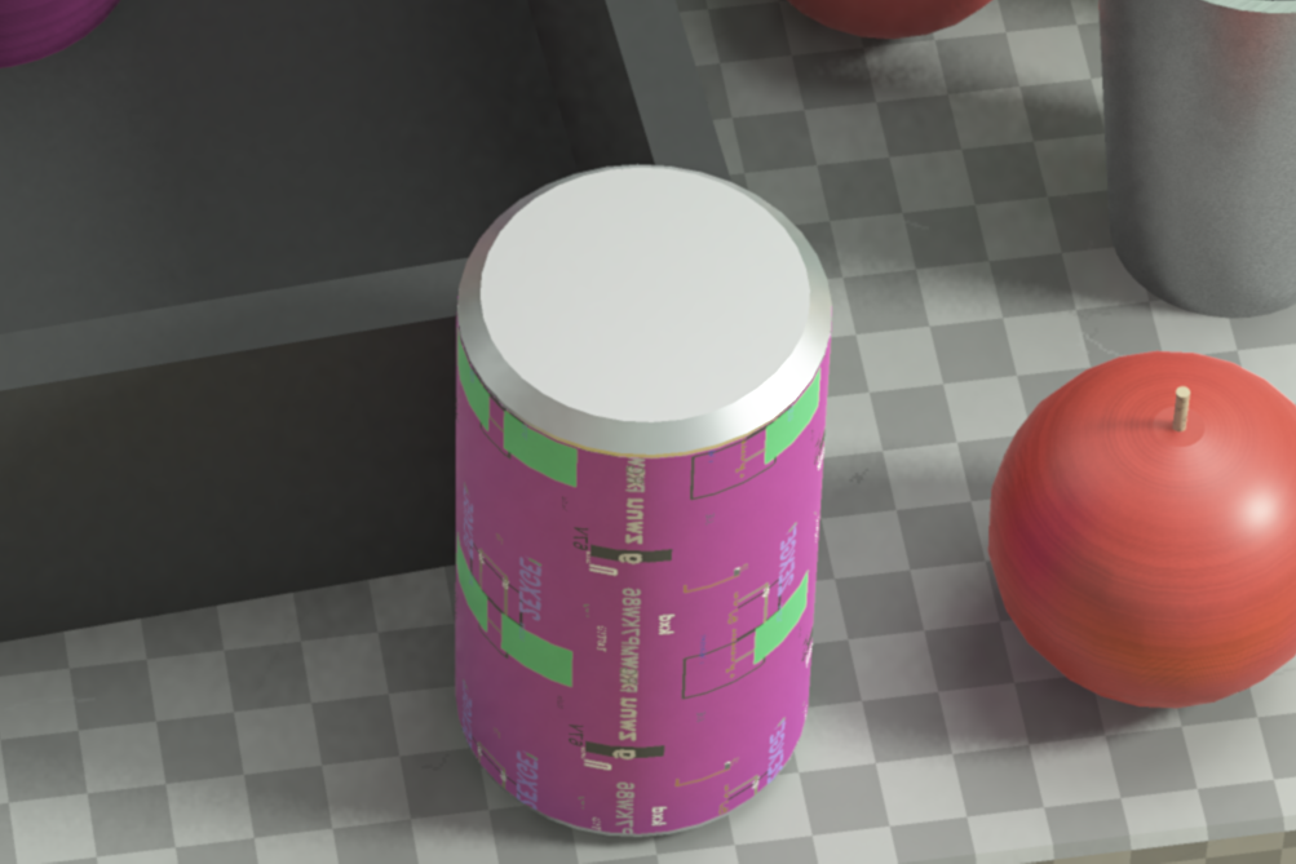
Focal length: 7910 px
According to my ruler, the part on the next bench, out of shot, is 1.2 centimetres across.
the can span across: 7 centimetres.
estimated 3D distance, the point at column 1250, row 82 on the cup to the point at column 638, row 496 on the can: 17 centimetres.
